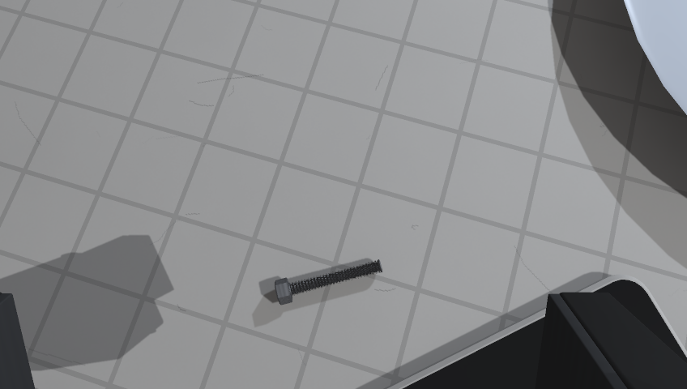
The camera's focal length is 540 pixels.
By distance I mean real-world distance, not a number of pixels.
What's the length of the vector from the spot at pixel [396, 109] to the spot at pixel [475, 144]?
34 millimetres.
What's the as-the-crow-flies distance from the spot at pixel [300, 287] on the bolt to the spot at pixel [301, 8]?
115 millimetres.
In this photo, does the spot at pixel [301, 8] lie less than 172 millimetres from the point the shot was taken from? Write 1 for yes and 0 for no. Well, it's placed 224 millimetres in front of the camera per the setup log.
0.
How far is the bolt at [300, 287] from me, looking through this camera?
189 millimetres.
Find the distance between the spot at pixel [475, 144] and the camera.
207 millimetres.
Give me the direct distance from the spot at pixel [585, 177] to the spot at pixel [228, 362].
147 millimetres.
